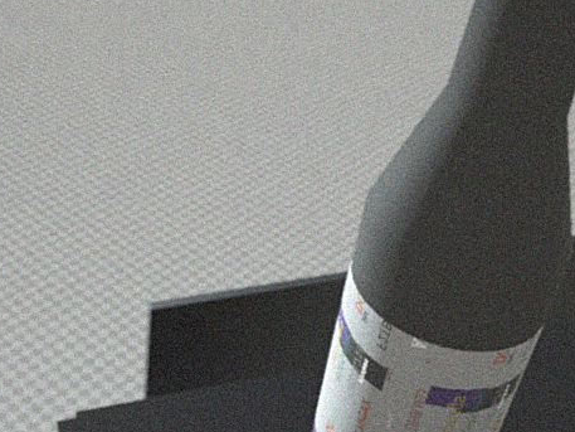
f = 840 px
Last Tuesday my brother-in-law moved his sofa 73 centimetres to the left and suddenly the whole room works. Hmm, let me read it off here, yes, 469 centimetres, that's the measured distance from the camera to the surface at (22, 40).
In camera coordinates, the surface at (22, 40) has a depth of 469 centimetres.
